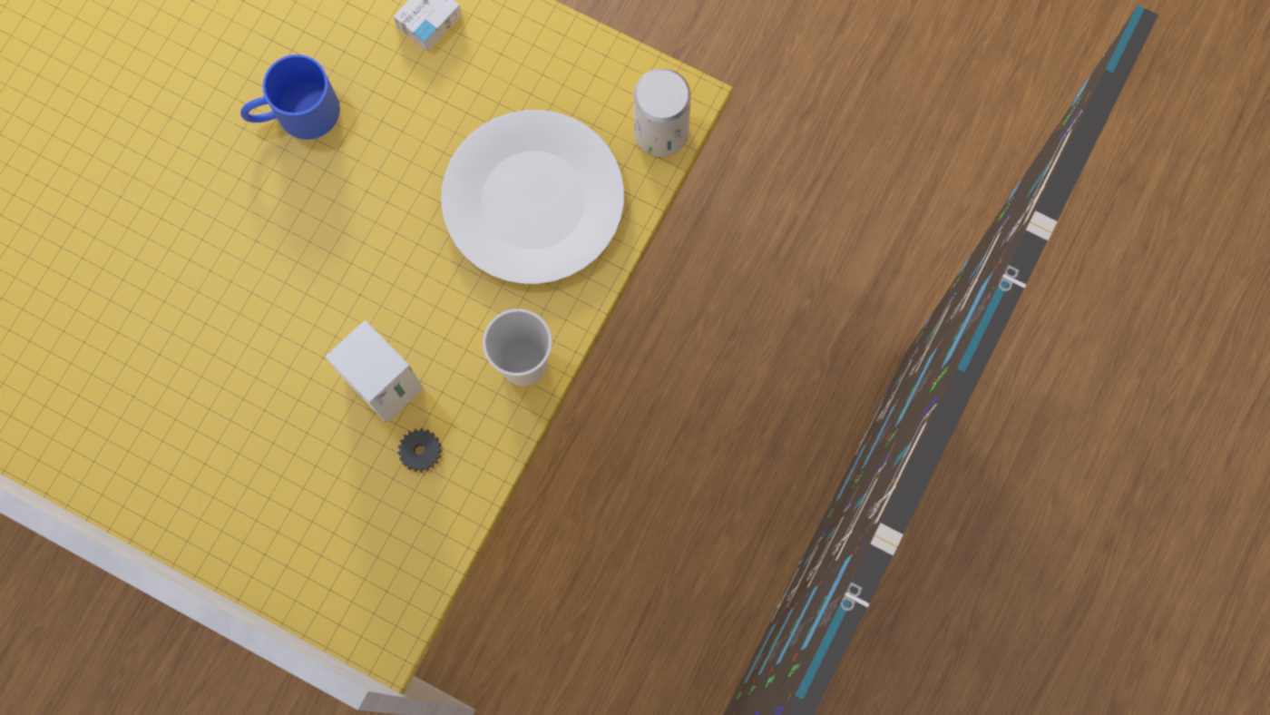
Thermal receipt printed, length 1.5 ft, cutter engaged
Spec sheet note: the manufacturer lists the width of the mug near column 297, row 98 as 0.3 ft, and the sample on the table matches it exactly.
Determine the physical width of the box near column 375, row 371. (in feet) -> 0.2 ft
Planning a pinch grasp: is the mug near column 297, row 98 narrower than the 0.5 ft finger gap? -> Yes
